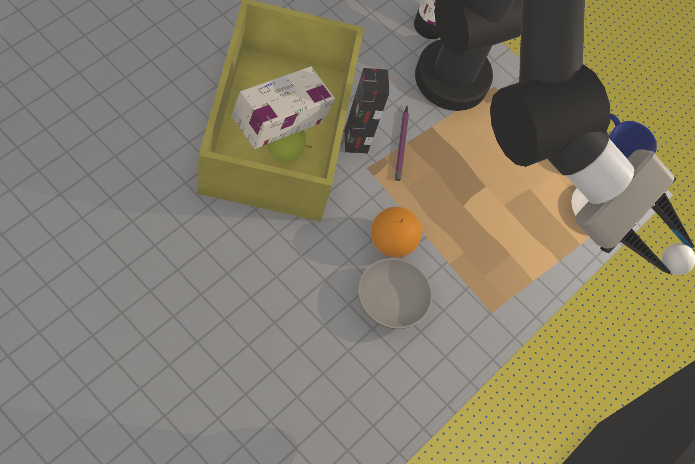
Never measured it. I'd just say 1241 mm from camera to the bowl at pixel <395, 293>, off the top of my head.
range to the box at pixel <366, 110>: 1487 mm
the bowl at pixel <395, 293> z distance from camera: 1501 mm
